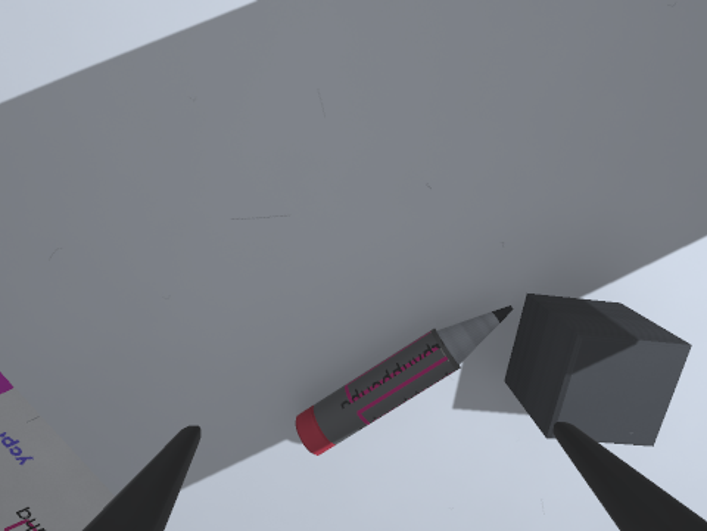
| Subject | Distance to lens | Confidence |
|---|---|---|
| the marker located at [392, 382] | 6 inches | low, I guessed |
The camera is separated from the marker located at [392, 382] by 6.8 inches.
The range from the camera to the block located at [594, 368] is 5.9 inches.
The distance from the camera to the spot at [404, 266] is 6.9 inches.
